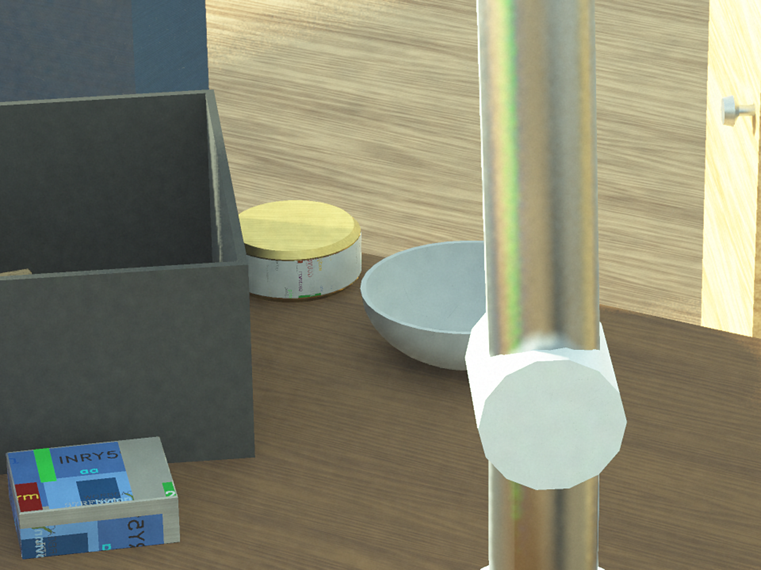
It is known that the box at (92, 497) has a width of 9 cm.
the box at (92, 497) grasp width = 9 cm
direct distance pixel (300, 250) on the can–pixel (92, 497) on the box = 33 cm
